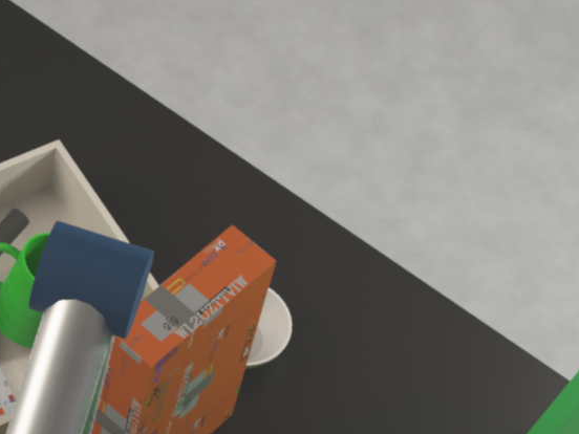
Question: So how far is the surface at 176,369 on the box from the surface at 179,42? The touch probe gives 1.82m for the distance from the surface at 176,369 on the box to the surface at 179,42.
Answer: 1.82m

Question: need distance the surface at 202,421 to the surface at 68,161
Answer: Roughly 0.39m

